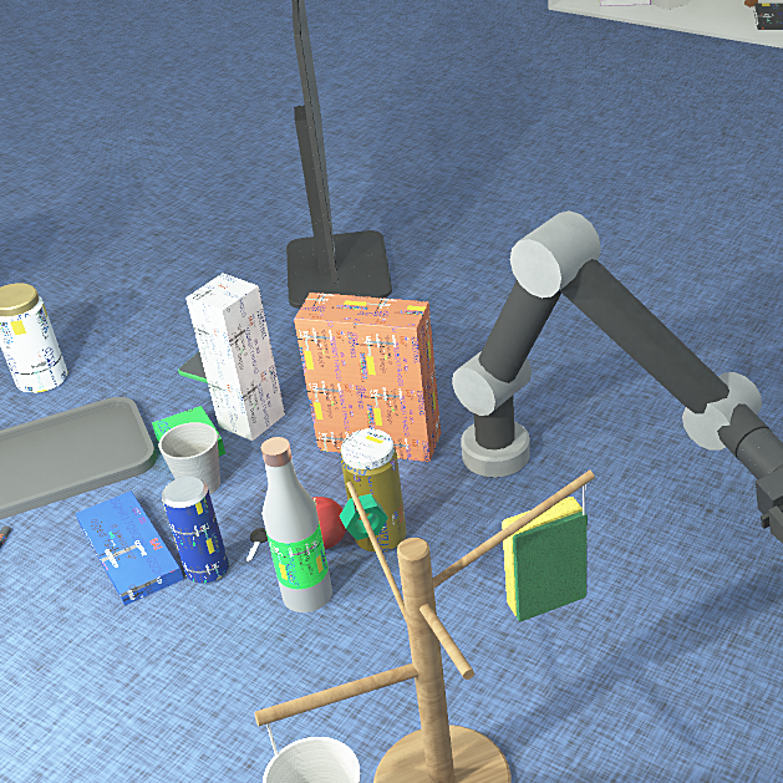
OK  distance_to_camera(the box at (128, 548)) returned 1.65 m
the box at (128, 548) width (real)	0.09 m
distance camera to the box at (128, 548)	1.65 m
